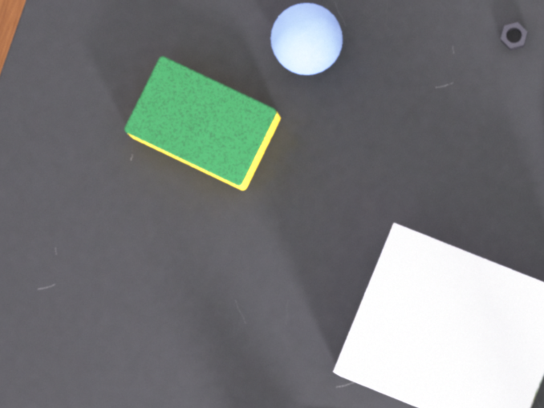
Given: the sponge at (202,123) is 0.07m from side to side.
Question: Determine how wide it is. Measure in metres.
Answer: 0.07

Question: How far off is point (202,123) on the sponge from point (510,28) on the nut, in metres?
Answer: 0.26

